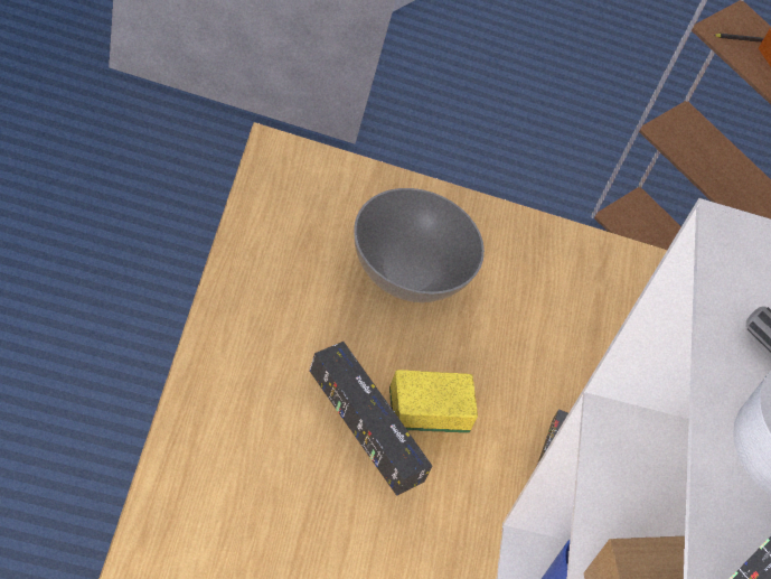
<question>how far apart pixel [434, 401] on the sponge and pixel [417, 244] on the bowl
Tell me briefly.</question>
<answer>roughly 0.27 meters</answer>
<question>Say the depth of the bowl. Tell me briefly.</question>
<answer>Somewhere near 1.83 meters.</answer>
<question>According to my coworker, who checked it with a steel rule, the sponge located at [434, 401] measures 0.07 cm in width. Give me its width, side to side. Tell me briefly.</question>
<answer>Roughly 0.07 meters. The 0.07 cm figure must have the wrong number or unit.</answer>
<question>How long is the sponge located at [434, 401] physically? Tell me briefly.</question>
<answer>0.1 meters, roughly.</answer>
